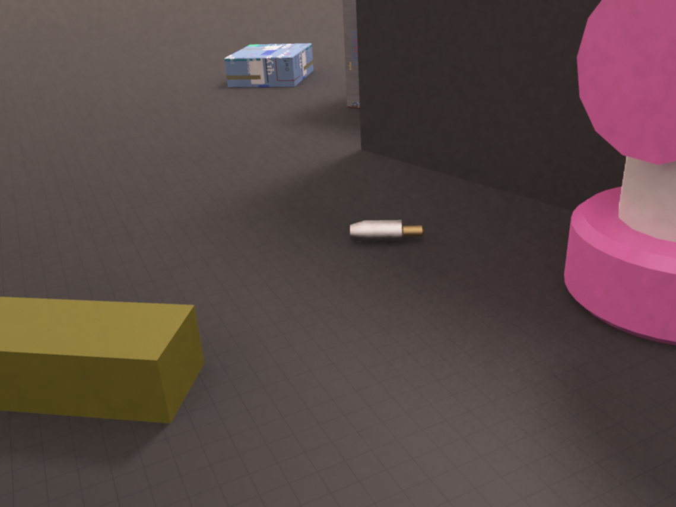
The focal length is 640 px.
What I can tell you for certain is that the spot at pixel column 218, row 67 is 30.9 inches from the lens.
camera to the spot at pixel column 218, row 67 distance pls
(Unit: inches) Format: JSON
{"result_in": 30.9}
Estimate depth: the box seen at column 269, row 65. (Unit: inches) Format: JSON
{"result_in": 26}
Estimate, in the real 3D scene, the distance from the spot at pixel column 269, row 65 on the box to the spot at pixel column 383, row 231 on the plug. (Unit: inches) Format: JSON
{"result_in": 15.6}
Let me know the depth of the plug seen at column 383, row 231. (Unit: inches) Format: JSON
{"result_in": 12.6}
